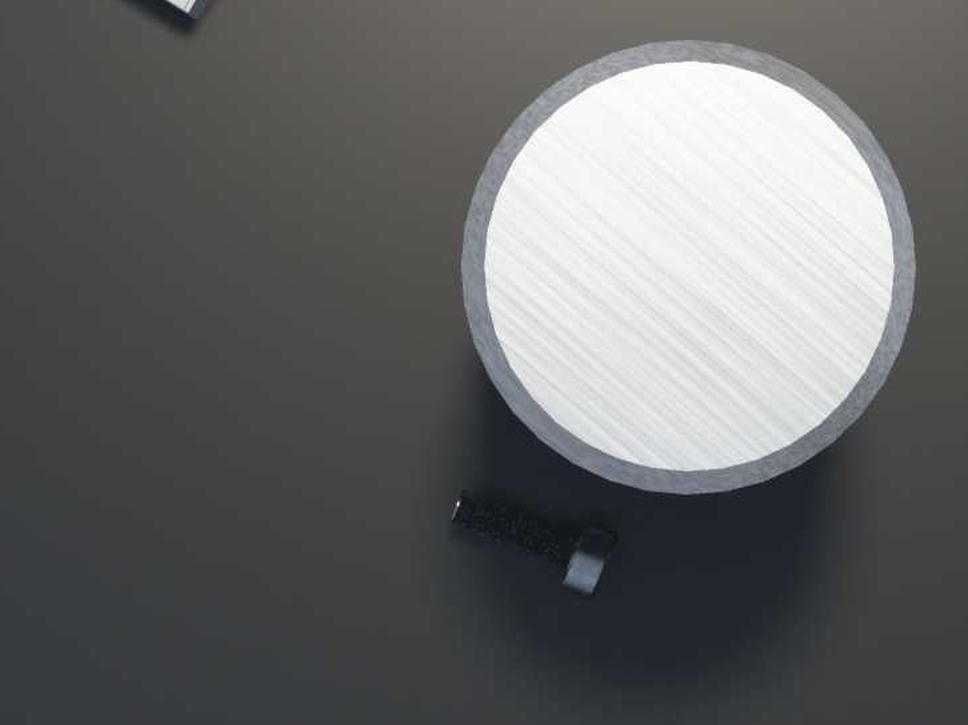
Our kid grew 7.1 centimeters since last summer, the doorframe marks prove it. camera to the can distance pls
The camera is 38.5 centimeters from the can.
